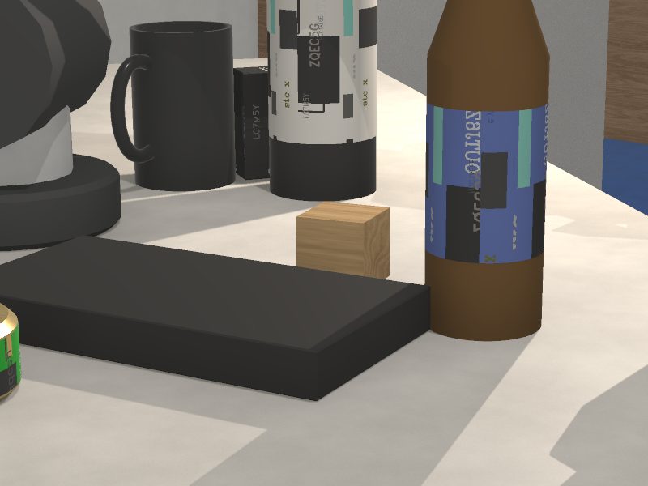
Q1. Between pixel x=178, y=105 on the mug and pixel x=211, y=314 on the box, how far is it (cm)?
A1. 37.3

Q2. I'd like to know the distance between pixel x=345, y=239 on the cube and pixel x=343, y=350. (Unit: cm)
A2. 14.9

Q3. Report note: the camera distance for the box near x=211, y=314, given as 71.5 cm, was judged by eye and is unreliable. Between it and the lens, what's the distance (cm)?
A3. 72.1

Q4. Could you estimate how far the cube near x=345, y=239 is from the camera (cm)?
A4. 83.1

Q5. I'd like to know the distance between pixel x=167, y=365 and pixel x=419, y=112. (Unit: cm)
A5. 71.8

